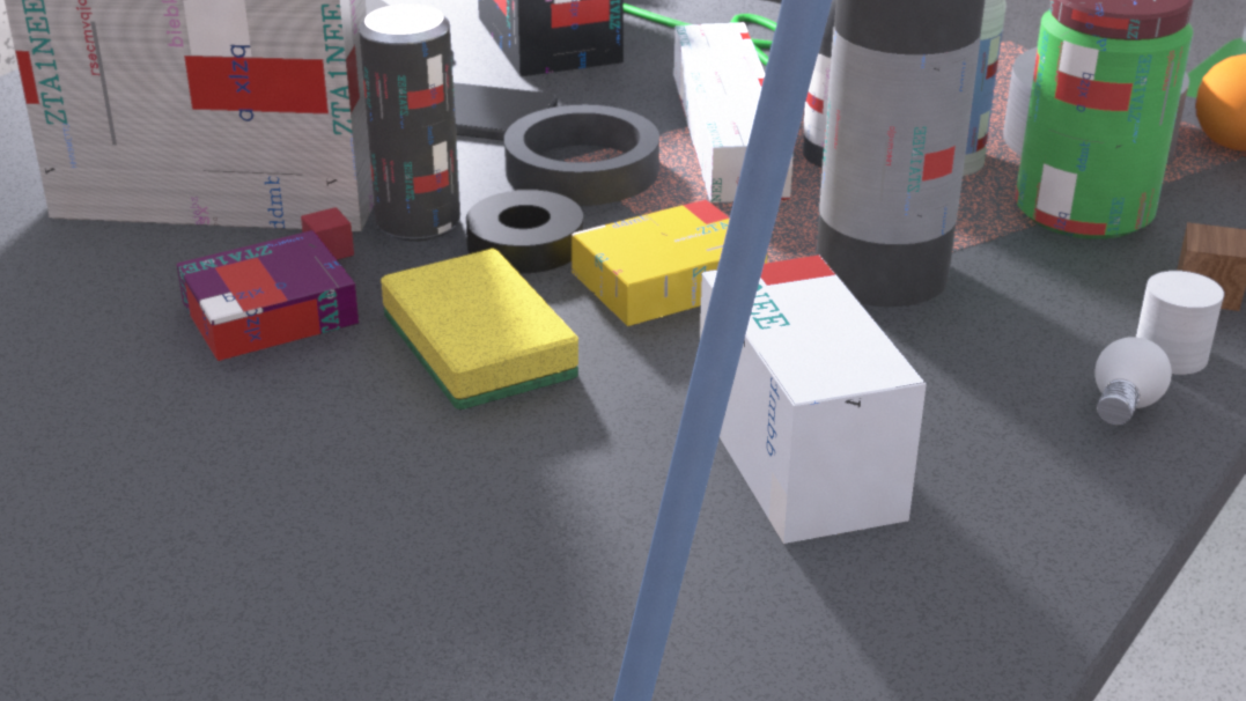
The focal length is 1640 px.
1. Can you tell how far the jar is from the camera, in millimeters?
~924 millimeters
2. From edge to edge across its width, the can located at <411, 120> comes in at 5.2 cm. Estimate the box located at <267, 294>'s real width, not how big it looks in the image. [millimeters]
~88 millimeters
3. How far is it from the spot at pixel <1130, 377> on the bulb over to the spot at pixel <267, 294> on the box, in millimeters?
~446 millimeters
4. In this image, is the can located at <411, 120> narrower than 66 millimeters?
yep
